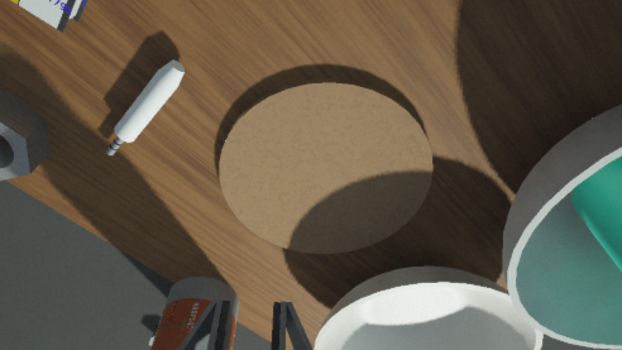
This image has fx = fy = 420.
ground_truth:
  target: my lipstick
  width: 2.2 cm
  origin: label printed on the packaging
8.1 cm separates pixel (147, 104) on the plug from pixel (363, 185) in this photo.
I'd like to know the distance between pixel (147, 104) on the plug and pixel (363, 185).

8.1 cm.

